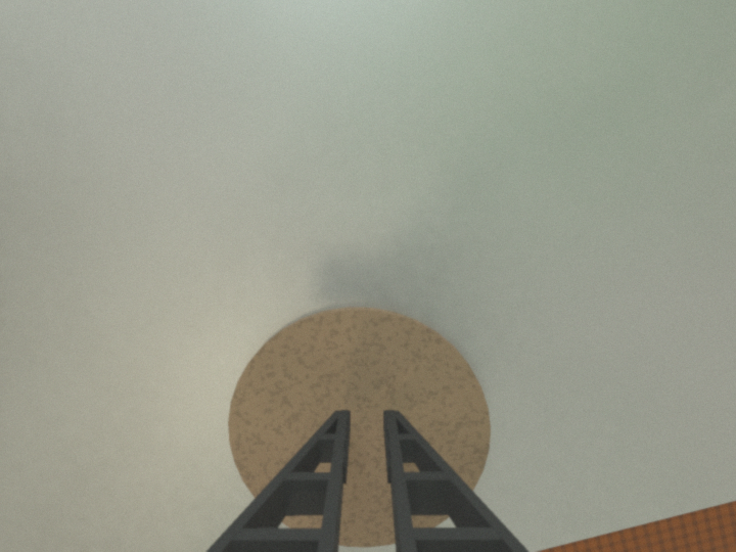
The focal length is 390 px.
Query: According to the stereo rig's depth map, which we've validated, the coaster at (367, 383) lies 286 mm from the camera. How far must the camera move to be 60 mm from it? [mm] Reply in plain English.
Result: Going by the figure you gave, it's 226 mm.
